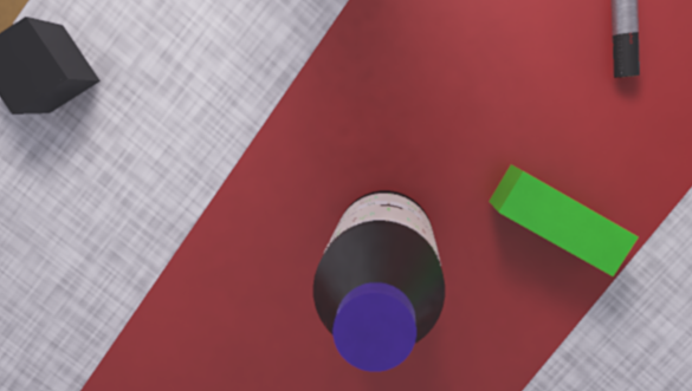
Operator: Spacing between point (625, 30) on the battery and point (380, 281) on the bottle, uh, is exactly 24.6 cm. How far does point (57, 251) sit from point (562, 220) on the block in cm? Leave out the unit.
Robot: 34.9
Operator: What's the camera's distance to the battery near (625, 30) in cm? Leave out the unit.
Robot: 38.8
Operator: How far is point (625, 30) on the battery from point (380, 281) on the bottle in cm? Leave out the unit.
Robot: 24.6
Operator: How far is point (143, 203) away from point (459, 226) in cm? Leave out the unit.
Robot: 22.1
